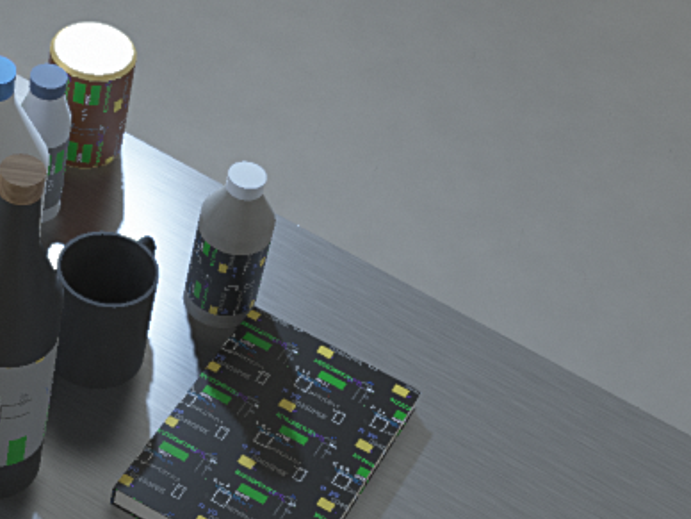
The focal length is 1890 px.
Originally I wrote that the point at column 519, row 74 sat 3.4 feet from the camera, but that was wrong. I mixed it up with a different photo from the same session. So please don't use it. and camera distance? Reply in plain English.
The point at column 519, row 74 sits about 11 feet away.
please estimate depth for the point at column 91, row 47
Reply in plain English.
It's about 5.2 feet away.
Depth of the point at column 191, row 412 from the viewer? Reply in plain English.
4.8 feet from the camera.
